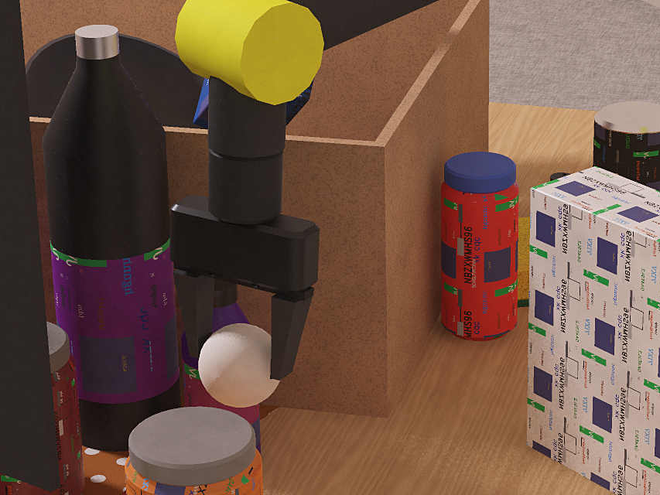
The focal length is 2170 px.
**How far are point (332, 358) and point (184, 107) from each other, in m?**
0.29 m

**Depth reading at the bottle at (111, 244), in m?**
1.54 m

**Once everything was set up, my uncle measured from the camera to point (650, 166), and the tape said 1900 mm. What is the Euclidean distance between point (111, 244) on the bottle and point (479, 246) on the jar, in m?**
0.33 m

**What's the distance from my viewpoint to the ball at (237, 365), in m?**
1.43 m

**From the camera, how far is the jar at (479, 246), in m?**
1.72 m

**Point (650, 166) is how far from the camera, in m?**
1.9 m

